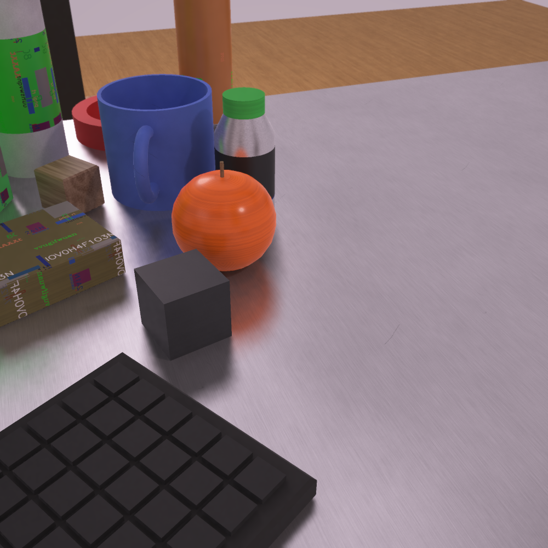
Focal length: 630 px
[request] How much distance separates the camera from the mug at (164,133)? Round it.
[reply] 46 centimeters
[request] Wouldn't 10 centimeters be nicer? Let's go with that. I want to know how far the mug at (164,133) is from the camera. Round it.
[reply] 46 centimeters
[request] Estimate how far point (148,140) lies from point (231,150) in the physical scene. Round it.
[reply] 6 centimeters
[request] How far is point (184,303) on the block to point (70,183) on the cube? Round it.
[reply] 19 centimeters
